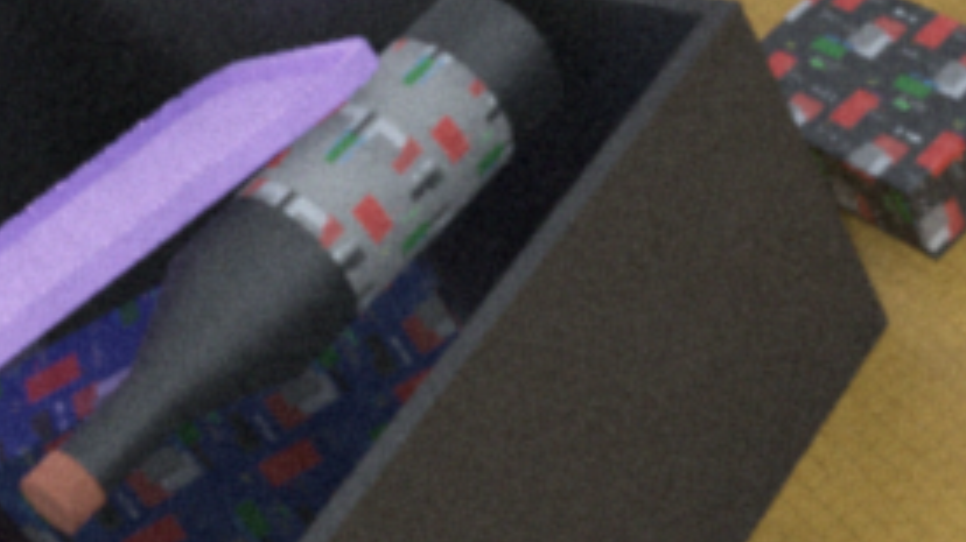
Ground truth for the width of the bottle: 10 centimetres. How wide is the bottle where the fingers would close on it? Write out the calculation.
Physical span = 10.0 cm, as given
There's nothing to calculate: the width is 10.0 cm.
